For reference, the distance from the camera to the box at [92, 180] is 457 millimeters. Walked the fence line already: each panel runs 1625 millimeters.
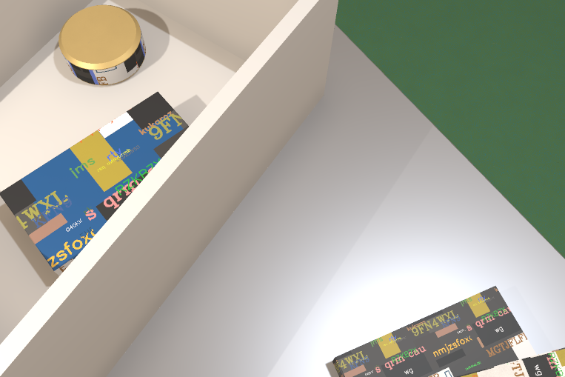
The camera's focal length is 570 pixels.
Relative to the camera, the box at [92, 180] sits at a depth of 457 millimeters.
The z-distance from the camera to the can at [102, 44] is 521 millimeters.
